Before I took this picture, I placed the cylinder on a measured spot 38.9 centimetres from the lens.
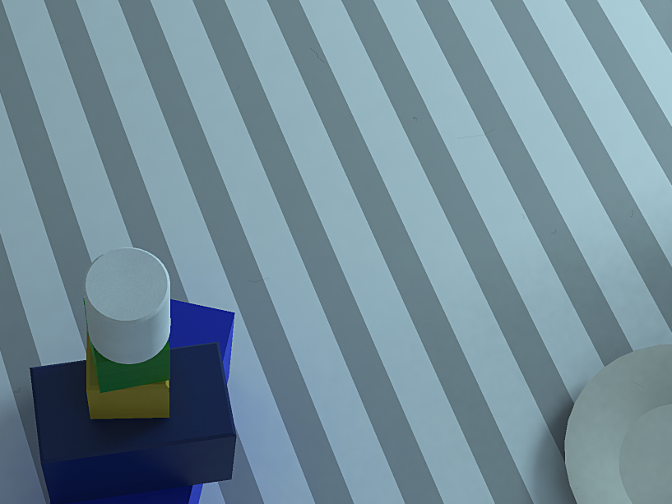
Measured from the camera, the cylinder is 38.9 centimetres away.
